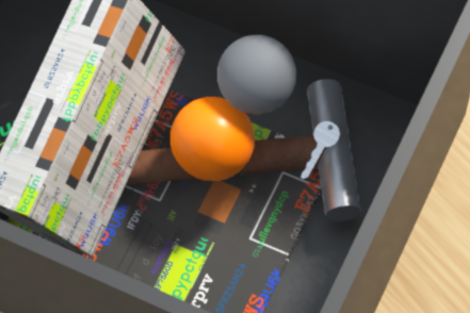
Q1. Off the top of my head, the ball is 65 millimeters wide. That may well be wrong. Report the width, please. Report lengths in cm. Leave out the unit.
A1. 5.5

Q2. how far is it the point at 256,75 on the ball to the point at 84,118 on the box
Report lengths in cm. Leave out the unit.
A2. 12.4

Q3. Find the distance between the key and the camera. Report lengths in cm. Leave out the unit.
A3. 101

